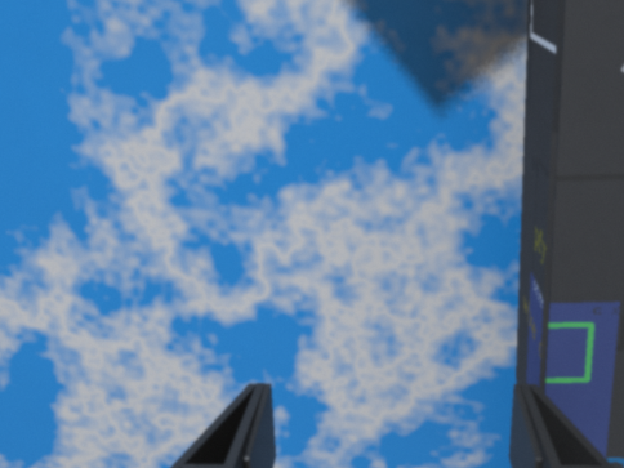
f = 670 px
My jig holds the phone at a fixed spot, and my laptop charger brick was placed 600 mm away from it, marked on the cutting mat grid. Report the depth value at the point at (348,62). 137 mm.
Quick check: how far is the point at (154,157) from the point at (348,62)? 48 mm.
